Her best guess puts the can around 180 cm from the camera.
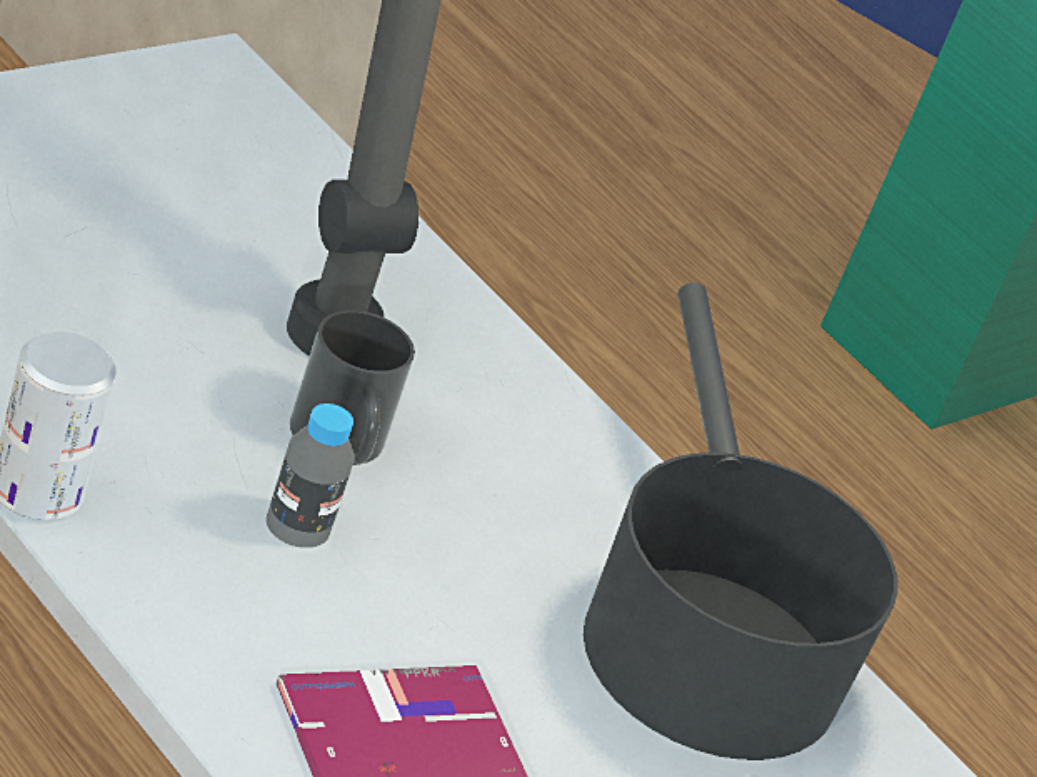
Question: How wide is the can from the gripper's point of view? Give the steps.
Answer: Distance from the camera: about 207.4 cm
Edge pixels: (5, 414), (98, 437)
Size in the image = sqrt((98 - 5)^2 + (437 - 414)^2) = 96 px
Focal length: about 3040 px
Real size = distance from the camera * size in the image / focal length = 207.4 * 96 / 3040 = 6.5 cm
